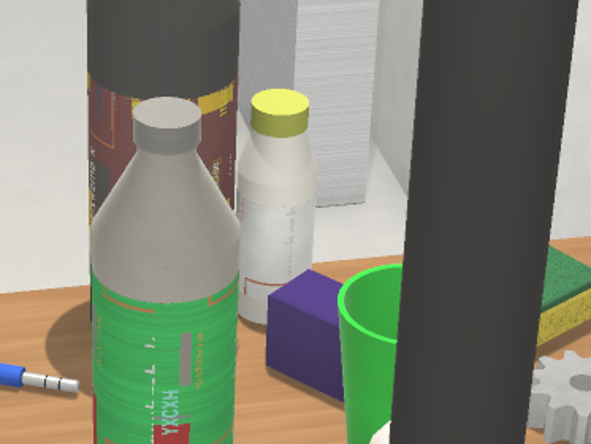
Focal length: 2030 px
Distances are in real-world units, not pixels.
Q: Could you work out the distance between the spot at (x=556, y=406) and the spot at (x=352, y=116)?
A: About 166.1 cm.
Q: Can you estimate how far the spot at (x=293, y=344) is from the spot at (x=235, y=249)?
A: About 14.2 cm.
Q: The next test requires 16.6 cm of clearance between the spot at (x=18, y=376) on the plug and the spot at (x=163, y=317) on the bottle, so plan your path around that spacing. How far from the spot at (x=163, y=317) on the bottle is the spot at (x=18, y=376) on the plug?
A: About 15.5 cm.
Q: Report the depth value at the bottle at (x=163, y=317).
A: About 90.5 cm.
